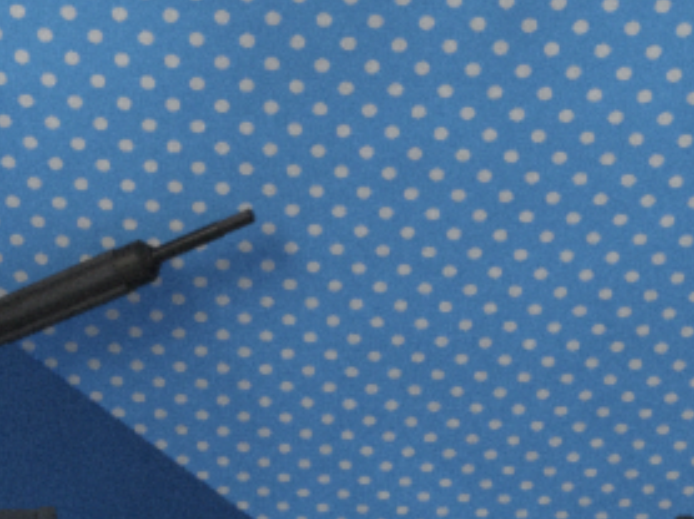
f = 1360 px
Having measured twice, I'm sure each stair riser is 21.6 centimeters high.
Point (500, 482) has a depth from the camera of 44.3 centimeters.
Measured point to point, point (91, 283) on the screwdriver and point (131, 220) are 2.1 centimeters apart.
